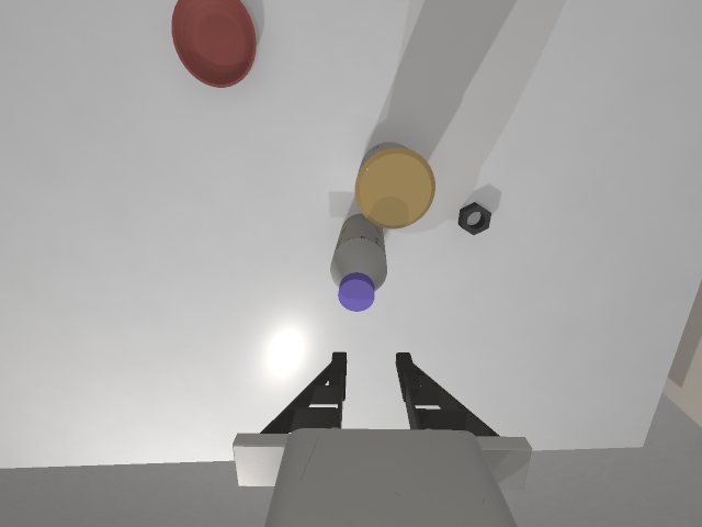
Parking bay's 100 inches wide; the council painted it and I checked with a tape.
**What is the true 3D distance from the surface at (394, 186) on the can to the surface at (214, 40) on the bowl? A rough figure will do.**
Approx. 10 inches

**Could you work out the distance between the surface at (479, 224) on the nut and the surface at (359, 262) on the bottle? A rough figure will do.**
Approx. 7 inches

